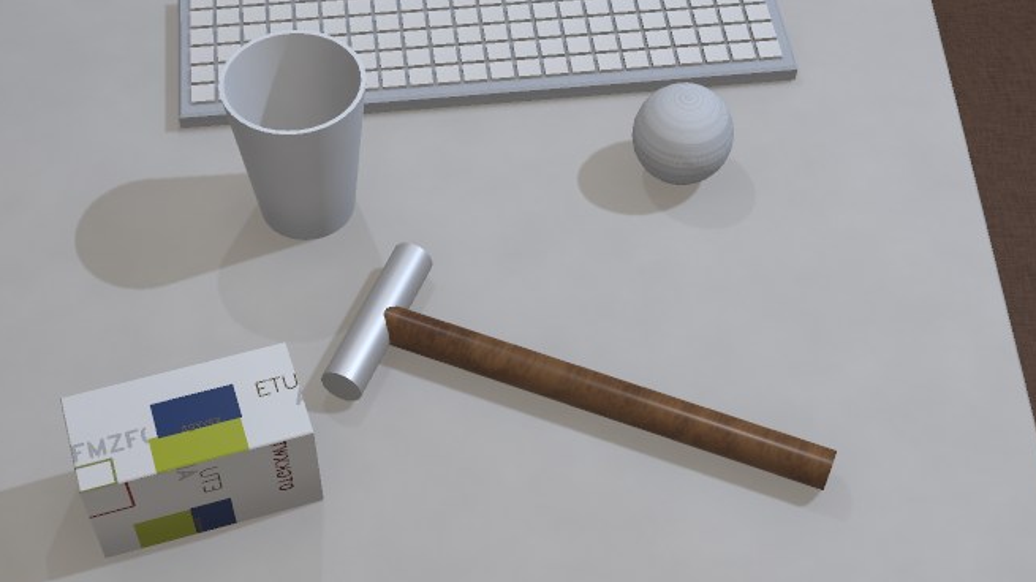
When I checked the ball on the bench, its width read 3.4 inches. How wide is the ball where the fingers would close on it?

No need to estimate: it's 3.4 inches.

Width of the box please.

6.9 inches wide.

